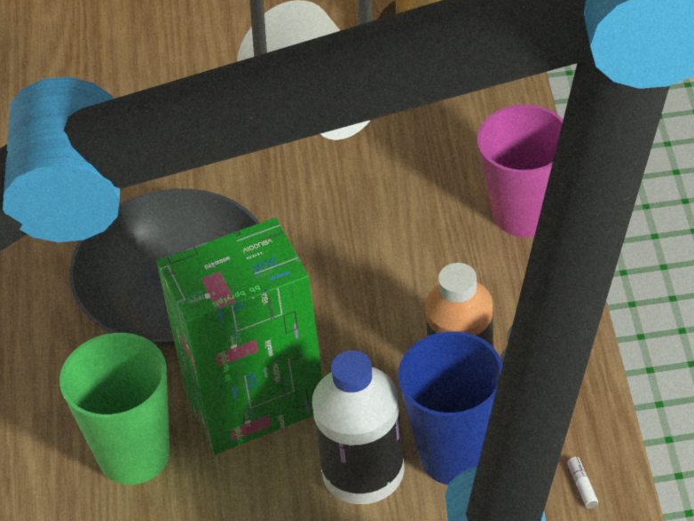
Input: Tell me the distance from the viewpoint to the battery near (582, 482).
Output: 1.6 m
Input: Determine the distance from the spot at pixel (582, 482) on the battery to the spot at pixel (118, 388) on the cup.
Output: 0.38 m
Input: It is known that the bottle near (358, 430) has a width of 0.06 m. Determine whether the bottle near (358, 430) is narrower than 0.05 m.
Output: nope
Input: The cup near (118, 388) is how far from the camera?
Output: 1.52 m
